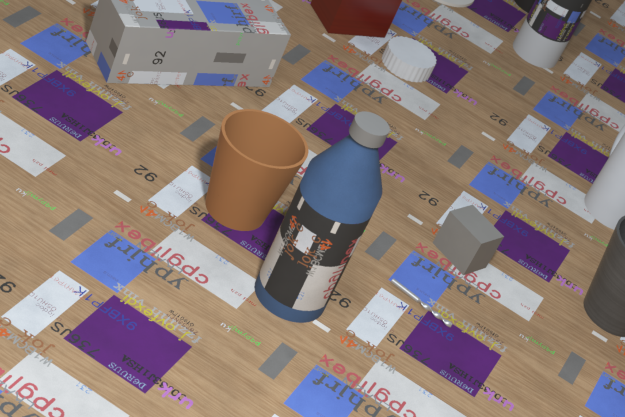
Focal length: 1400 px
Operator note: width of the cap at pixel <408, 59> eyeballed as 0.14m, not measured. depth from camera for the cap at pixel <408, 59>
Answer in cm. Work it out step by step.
True size ~ 5.8 cm
Endpoints: (386, 47), (431, 70)
Apparent size = sqrt((431 - 386)**2 + (70 - 47)**2) = 51 px
Distance = focal length * true size / apparent size = 1400 * 5.8 / 51 = 159.2 cm
